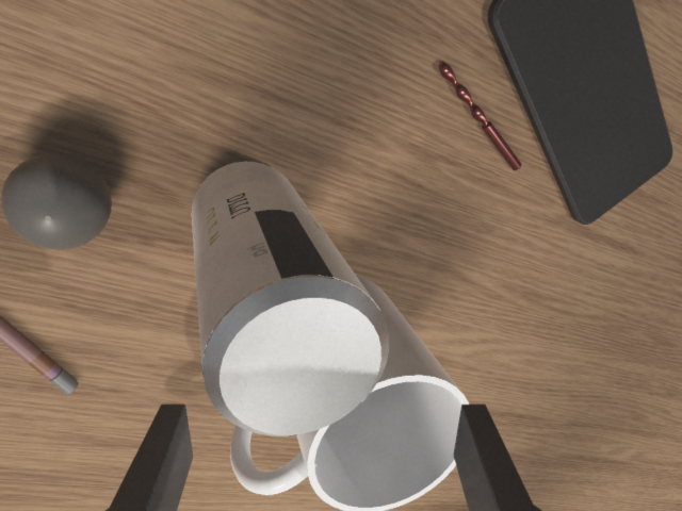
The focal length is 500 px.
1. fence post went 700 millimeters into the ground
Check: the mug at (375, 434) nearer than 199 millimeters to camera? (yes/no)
no
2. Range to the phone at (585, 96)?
272 millimeters
